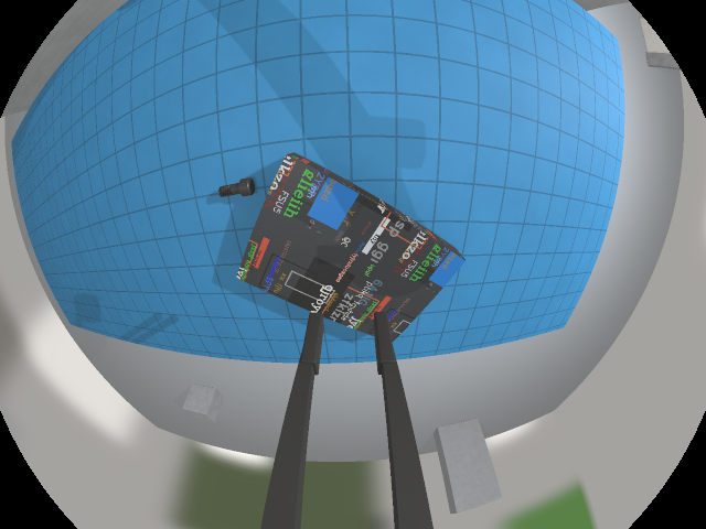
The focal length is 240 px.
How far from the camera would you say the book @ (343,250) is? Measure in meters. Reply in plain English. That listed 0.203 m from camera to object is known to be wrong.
0.229 m, roughly.

